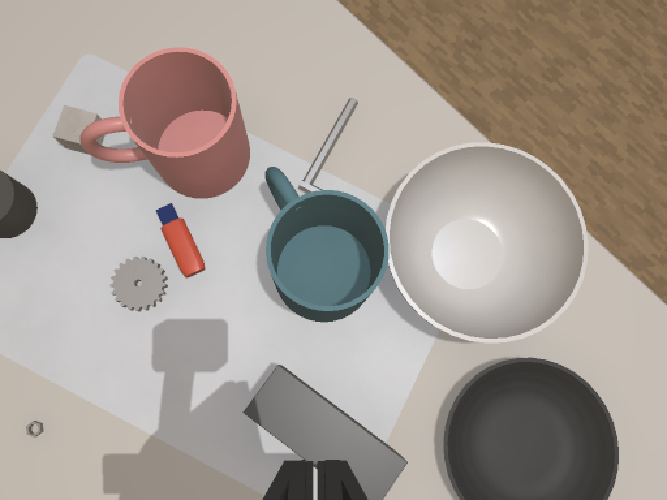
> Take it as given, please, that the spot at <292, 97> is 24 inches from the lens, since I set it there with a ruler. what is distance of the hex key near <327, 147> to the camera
23 inches
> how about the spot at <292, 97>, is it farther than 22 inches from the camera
Yes
